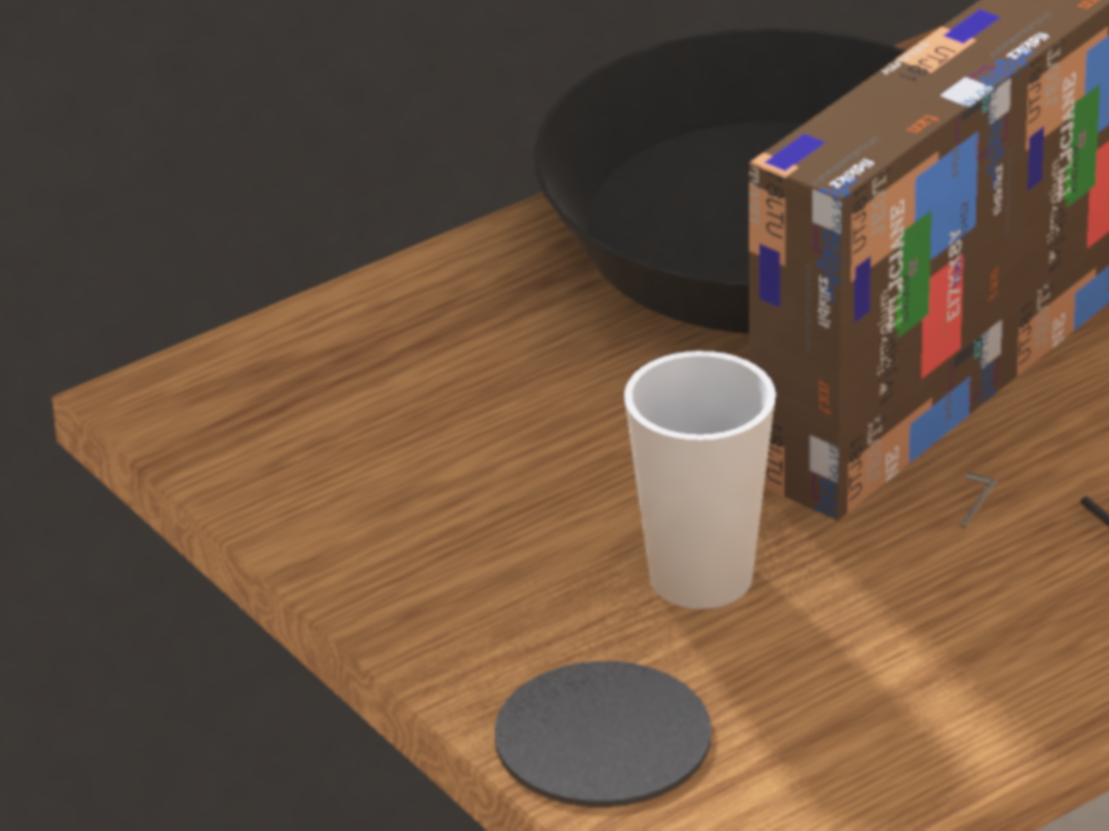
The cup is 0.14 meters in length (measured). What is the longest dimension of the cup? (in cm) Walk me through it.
True span = 14.0 cm (as stated)
No estimate is needed, so the answer is 14.0 cm.
